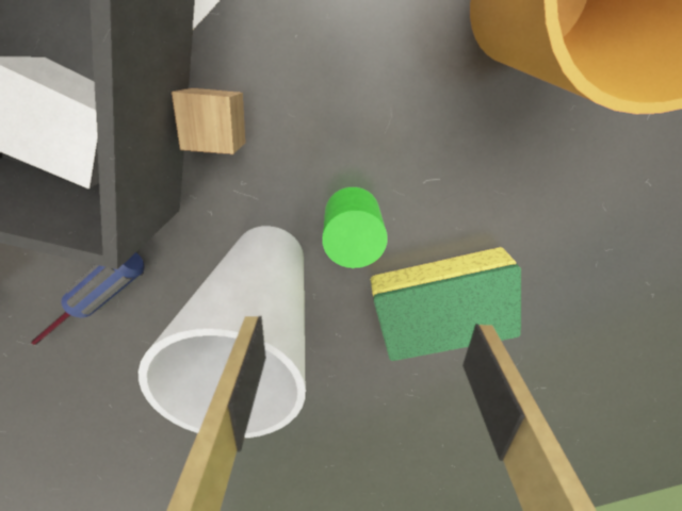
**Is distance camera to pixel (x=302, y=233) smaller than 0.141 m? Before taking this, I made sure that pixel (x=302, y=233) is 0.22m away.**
No

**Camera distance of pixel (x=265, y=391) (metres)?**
0.166 m

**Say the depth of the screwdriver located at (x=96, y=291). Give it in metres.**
0.214 m

